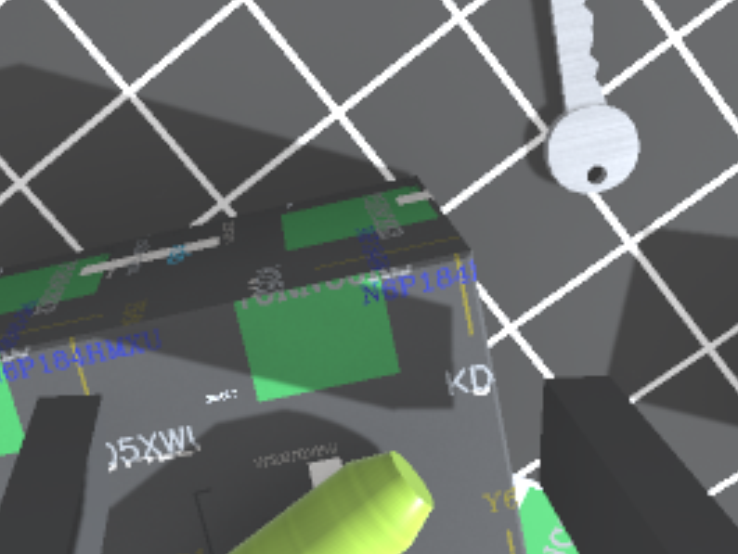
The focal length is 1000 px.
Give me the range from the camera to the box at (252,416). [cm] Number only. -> 16.8
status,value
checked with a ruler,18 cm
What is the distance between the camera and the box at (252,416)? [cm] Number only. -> 18
